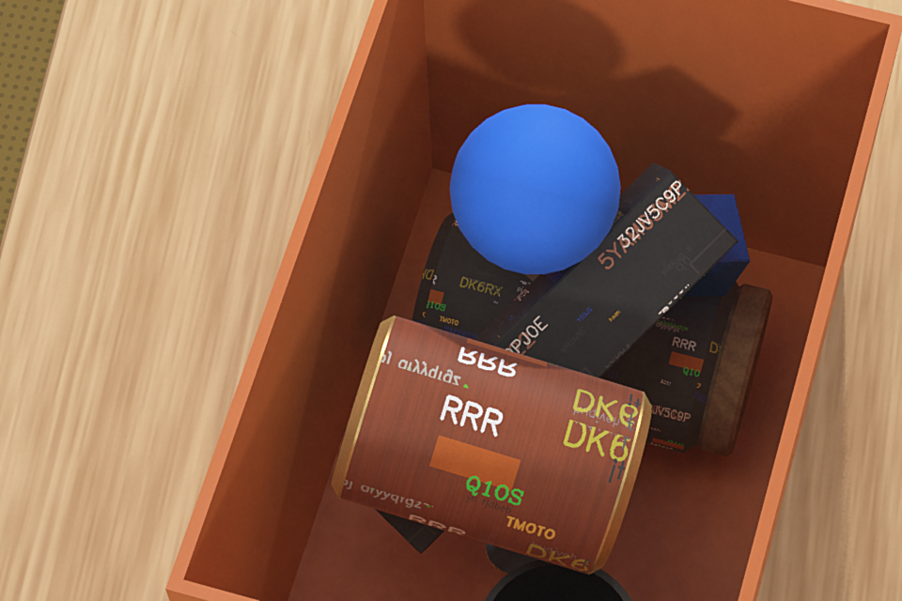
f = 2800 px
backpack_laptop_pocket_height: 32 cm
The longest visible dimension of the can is 11 cm.
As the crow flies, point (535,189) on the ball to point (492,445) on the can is 9.9 cm.
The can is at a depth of 105.3 cm.
